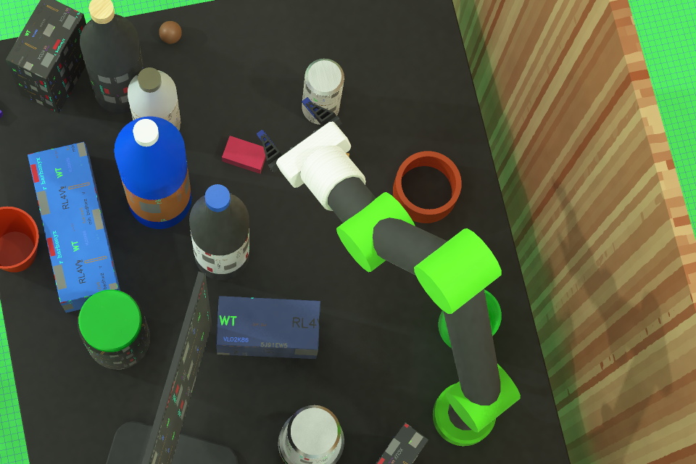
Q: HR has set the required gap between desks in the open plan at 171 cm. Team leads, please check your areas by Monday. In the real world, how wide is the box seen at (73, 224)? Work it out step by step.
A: Depth ≈ 213.9 cm
Edge pixels: (45, 233), (104, 220)
Span in the image = √((104 − 45)² + (233 − 220)²) = 60 px
Focal length ≈ 1600 px
True span = depth × span in the image ÷ focal length = 213.9 × 60 ÷ 1600 = 8.0 cm
